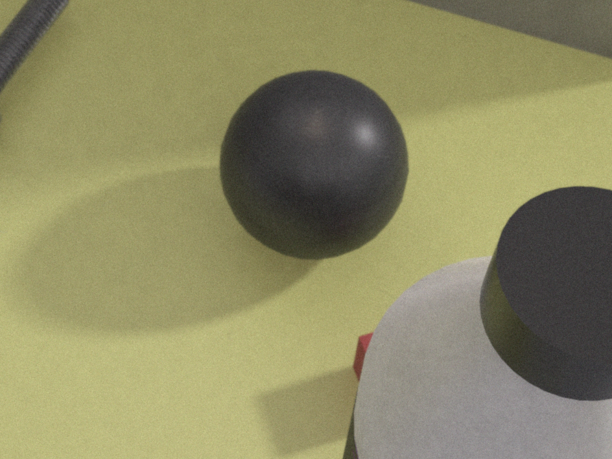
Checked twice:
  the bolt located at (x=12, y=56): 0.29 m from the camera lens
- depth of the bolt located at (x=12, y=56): 0.29 m
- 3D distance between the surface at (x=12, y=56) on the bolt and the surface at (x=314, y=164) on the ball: 0.1 m
